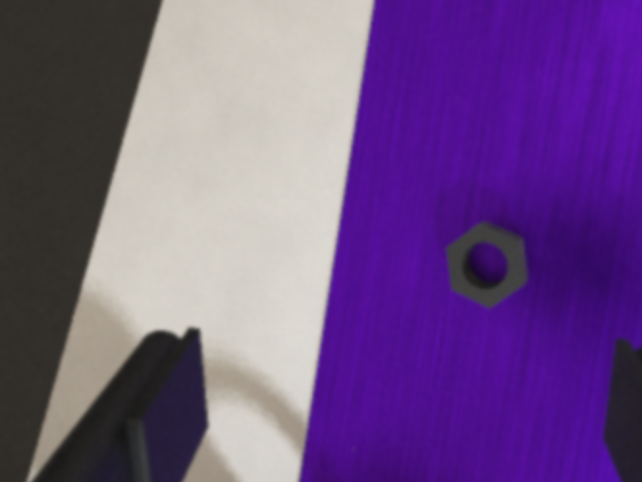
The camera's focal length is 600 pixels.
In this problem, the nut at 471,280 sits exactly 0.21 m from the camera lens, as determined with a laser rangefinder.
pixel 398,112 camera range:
0.224 m.
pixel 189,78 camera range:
0.265 m.
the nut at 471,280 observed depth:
0.21 m.
